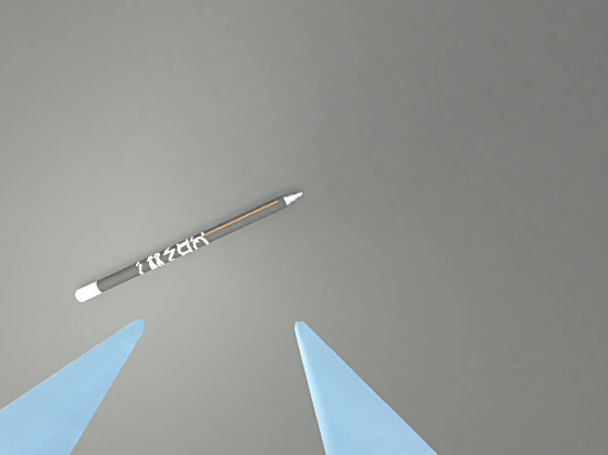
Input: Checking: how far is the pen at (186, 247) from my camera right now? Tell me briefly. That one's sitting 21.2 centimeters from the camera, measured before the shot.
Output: That's 21.2 centimeters.
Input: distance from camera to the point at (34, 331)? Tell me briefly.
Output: 21.4 centimeters.
